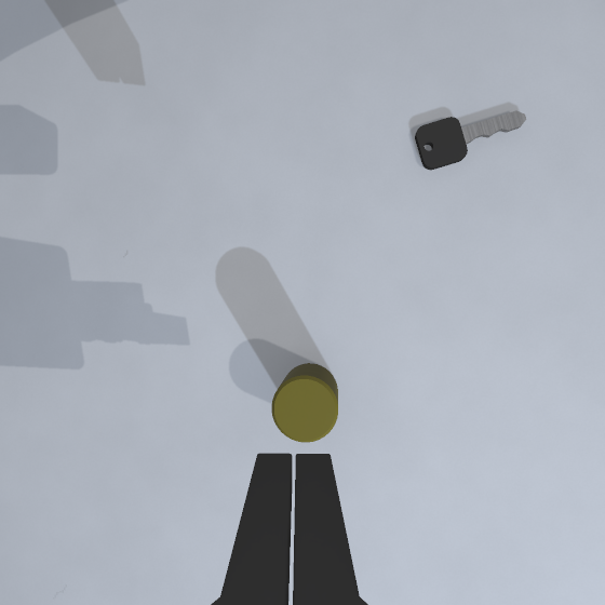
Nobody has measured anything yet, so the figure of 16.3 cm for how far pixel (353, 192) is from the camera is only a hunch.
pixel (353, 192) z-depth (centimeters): 18.7
